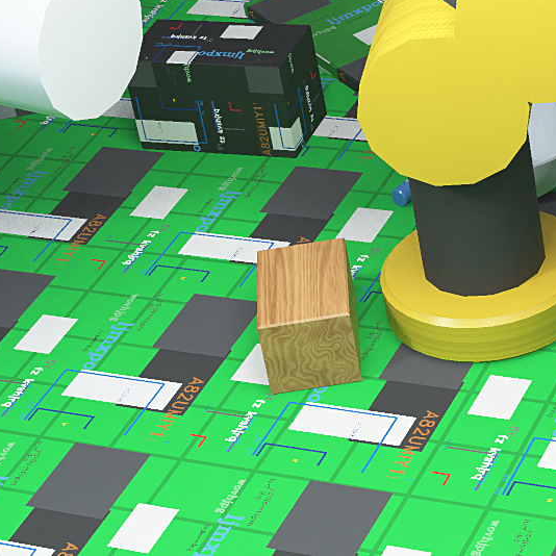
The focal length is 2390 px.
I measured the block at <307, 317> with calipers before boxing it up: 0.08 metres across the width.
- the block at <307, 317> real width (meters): 0.08
